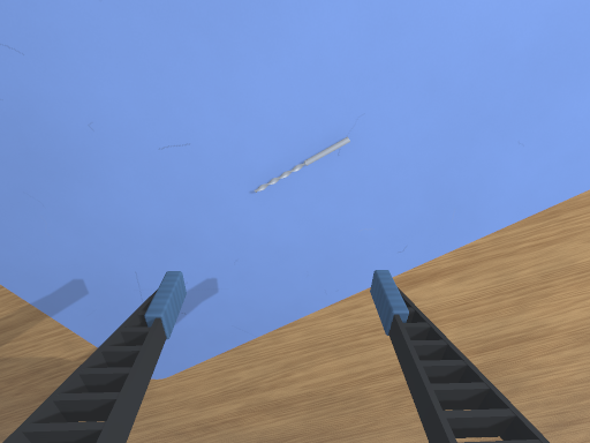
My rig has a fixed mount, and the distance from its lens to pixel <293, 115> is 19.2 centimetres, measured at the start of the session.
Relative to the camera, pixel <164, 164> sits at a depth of 20.4 centimetres.
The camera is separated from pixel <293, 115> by 19.2 centimetres.
